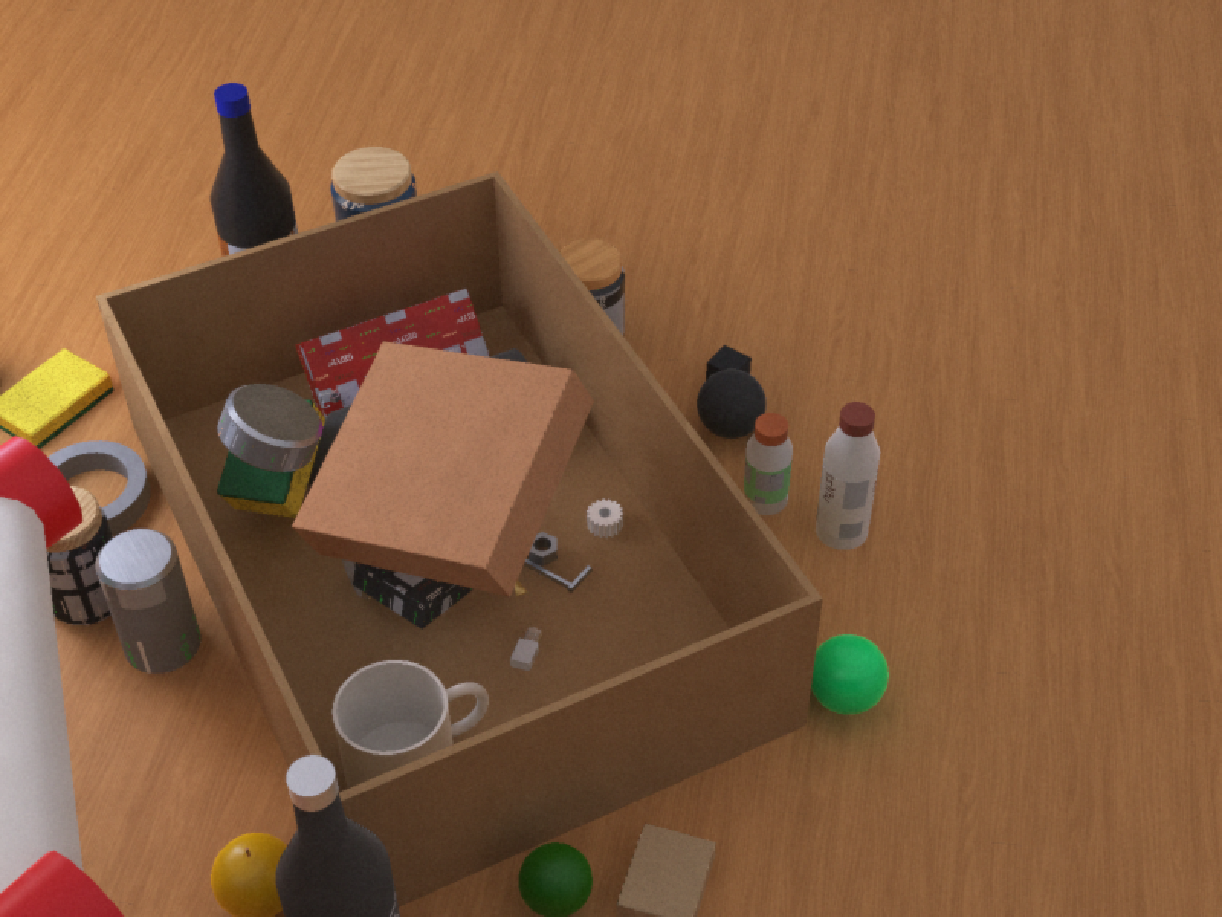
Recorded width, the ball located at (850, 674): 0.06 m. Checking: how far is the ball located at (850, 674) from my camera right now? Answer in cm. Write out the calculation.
Physical span = 6.0 cm (as stated)
Edges: (813, 669), (887, 679)
Span in pixels = √((887 - 813)² + (679 - 669)²) = 75 px
Focal length ≈ 1760 px
Depth = focal length · physical span / span in pixels = 1760 · 6.0 / 75 = 140.8 cm
